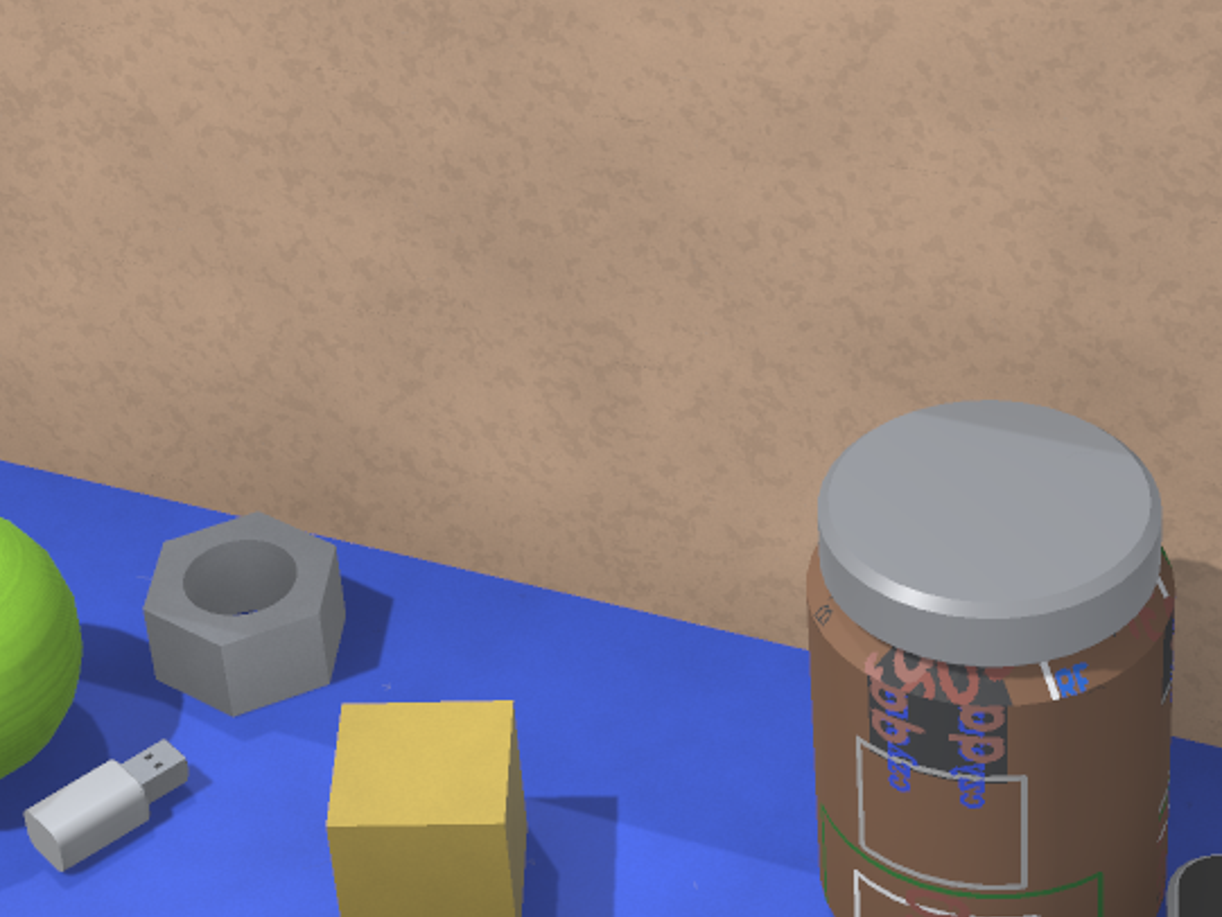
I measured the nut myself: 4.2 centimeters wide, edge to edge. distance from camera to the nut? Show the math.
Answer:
Actual span = 4.2 cm (given)
Edge pixels: (147, 632), (342, 595)
Span in the image = √((342 - 147)² + (632 - 595)²) = 198 px
Focal length ≈ 3520 px
Depth = focal length × actual span / span in the image = 3520 × 4.2 / 198 = 74.7 cm
